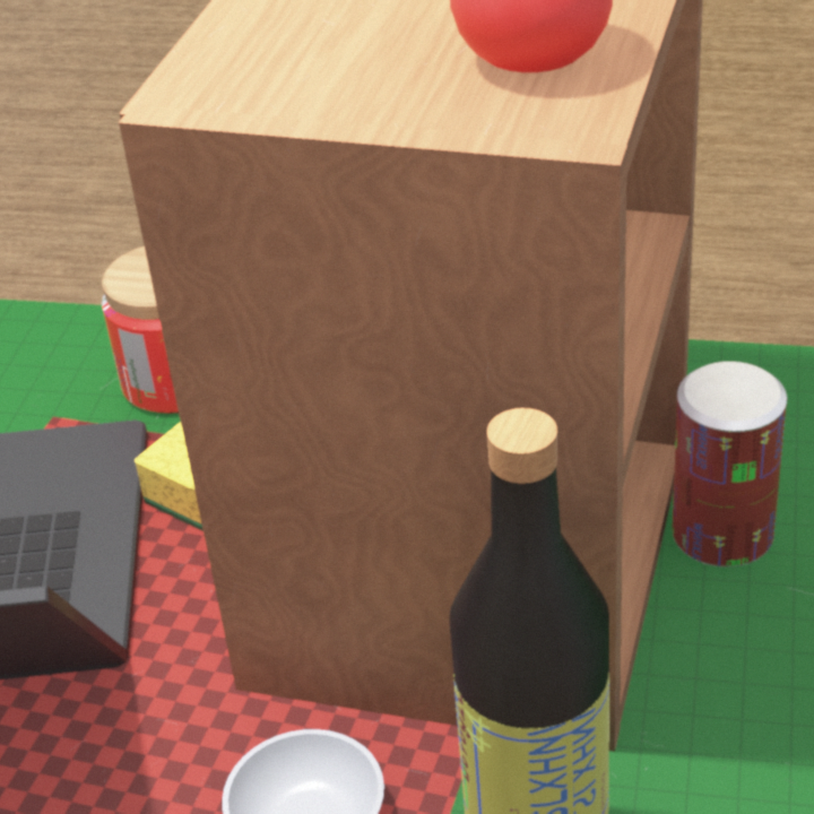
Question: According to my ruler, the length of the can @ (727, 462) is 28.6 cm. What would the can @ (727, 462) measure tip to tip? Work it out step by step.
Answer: Physical span = 28.6 cm (as stated)
There's nothing to calculate: the length is 28.6 cm.
